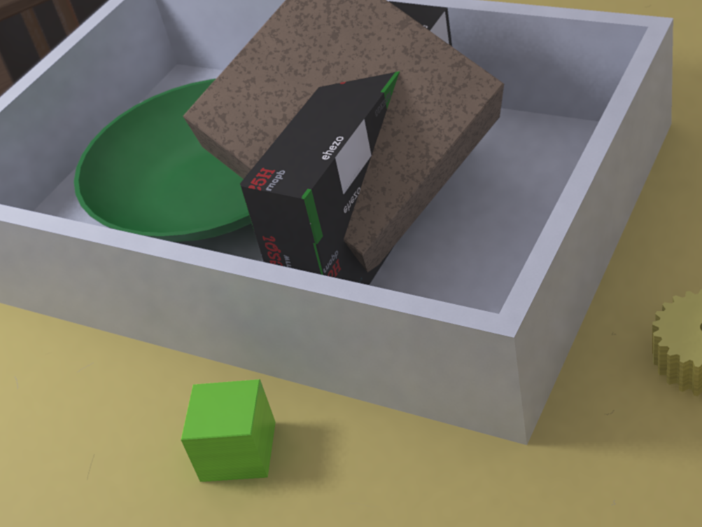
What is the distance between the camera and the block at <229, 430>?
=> 0.514 m
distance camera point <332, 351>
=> 0.54 m
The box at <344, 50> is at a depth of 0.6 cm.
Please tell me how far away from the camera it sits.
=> It looks closer to 0.597 m, so I'd double-check that 0.6 cm.
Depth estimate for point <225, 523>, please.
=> 0.518 m
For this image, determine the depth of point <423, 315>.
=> 0.488 m
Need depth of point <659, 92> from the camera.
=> 0.63 m
